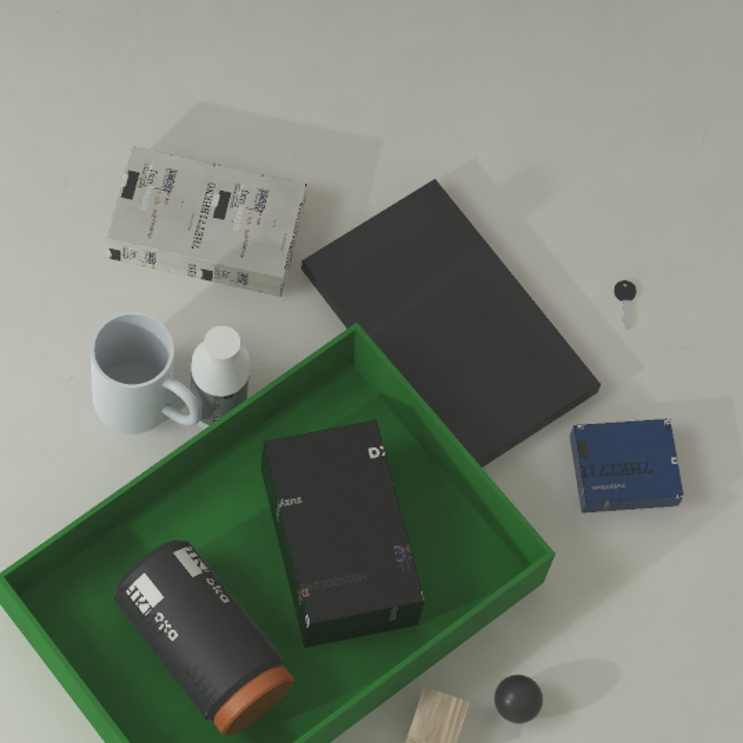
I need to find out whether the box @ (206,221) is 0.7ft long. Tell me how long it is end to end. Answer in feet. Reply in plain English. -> The span of the box @ (206,221) along its longest direction is 0.5ft.
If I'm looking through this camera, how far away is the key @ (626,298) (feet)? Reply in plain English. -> In camera coordinates, the key @ (626,298) has a depth of 7.9ft.
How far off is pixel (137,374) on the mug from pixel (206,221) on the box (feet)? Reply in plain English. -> Measured point to point, pixel (206,221) on the box and pixel (137,374) on the mug are 0.5ft apart.
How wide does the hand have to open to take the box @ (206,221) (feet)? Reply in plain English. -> For the box @ (206,221), the width is 0.3ft.
